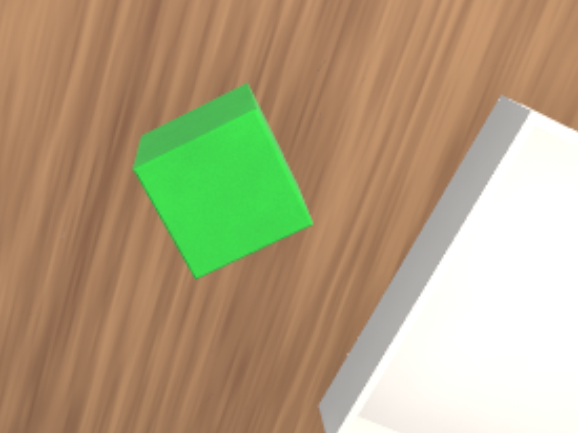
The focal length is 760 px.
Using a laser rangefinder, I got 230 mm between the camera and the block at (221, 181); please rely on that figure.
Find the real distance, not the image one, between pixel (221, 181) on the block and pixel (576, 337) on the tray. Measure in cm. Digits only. 16.5
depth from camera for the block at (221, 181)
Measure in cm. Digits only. 23
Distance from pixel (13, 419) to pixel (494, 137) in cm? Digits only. 21.2
